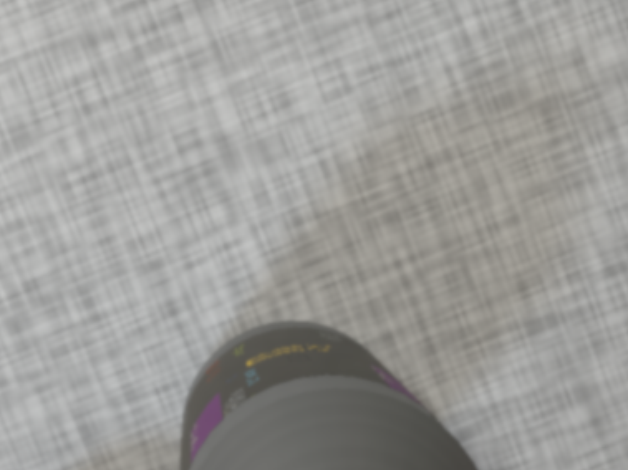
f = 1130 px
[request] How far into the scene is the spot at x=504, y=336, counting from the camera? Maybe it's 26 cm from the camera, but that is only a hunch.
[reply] 34 cm
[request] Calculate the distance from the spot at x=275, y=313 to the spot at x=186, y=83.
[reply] 7.2 cm
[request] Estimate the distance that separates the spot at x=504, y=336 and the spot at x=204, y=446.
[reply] 12.9 cm
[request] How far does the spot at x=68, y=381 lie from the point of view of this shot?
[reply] 32.7 cm
